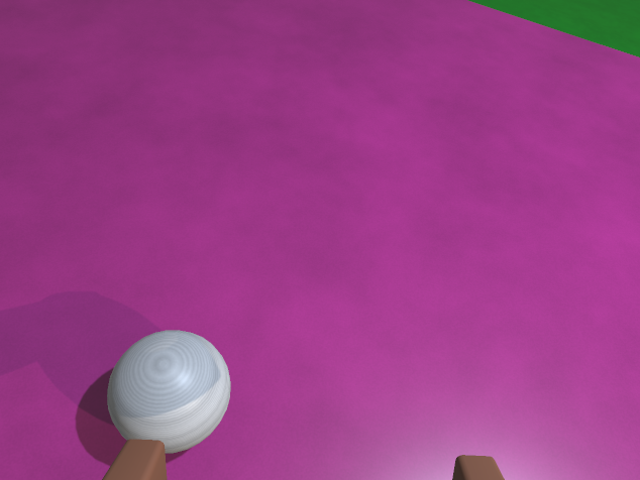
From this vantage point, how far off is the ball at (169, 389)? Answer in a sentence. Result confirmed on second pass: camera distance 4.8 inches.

The camera is separated from the ball at (169, 389) by 4.8 inches.

